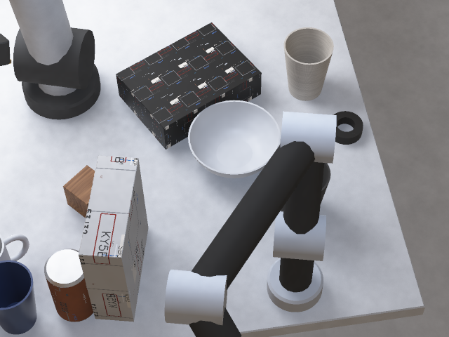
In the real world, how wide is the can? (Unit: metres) ~0.06 metres
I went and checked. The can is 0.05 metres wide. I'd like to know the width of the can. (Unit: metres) 0.05 metres
